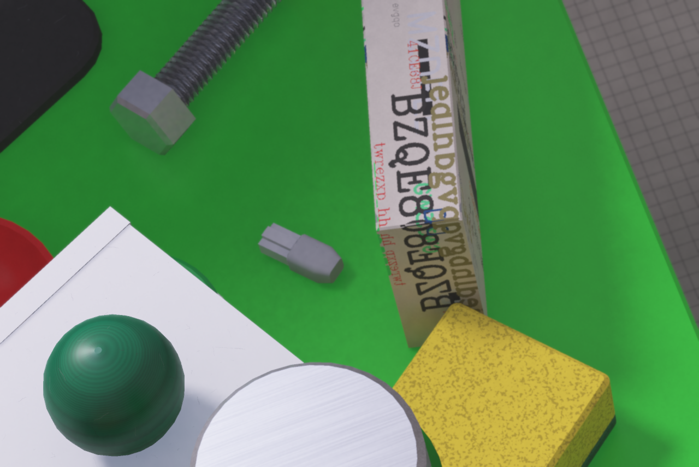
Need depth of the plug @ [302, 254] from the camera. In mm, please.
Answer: 1221 mm
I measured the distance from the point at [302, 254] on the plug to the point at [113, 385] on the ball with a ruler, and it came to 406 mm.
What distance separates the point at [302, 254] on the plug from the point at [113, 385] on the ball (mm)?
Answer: 406 mm
